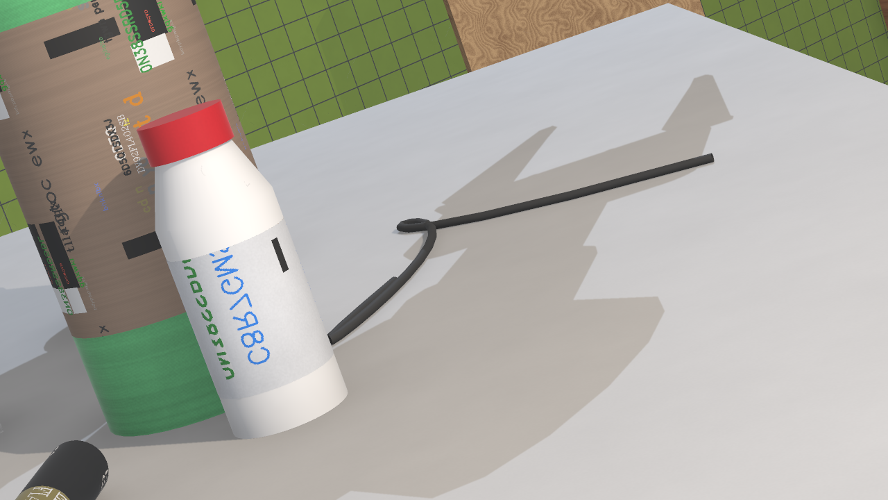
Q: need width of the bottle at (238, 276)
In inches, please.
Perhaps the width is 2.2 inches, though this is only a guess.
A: roughly 1.6 inches
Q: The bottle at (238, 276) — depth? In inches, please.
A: It's 23.9 inches away.
